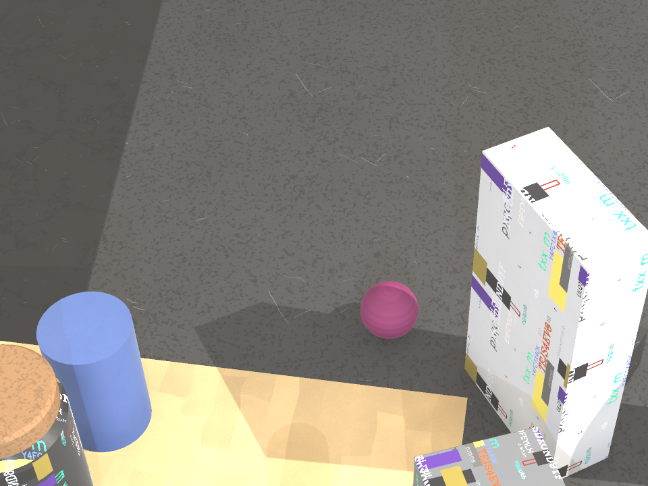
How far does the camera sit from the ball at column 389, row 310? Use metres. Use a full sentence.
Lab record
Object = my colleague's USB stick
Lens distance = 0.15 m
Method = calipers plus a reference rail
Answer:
The scene depth at the ball at column 389, row 310 is 0.76 m.
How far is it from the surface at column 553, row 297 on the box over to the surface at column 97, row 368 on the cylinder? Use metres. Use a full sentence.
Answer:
The direct distance between the surface at column 553, row 297 on the box and the surface at column 97, row 368 on the cylinder works out to 0.25 m.
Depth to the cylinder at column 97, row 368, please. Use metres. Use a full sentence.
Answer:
Along the camera's viewing axis, the cylinder at column 97, row 368 is 0.68 m out.
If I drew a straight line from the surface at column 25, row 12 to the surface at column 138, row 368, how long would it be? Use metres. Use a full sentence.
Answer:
The vector from the surface at column 25, row 12 to the surface at column 138, row 368 has a length of 1.85 m.
